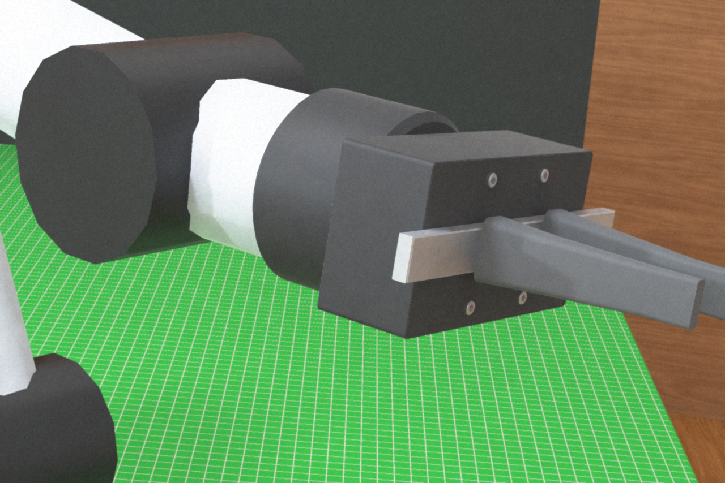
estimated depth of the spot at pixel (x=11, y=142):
2049 millimetres
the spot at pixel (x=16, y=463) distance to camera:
806 millimetres
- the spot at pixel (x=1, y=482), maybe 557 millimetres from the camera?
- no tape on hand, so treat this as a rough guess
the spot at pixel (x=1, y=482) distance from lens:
800 millimetres
